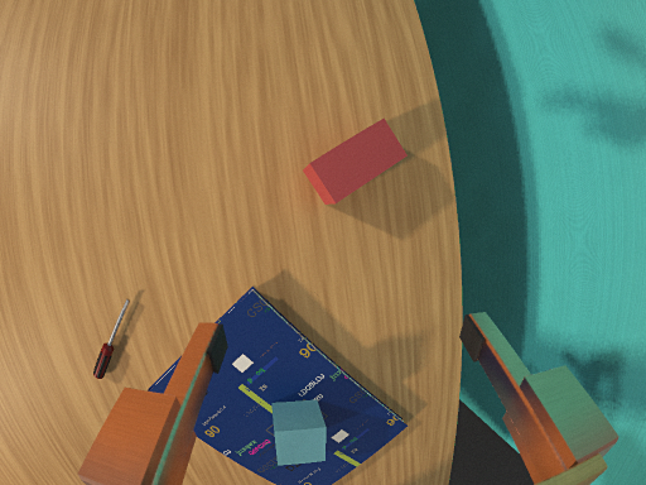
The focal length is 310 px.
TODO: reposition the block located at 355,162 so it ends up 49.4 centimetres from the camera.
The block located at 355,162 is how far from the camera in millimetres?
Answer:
approx. 224 millimeters
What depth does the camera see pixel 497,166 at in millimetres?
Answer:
approx. 574 millimeters
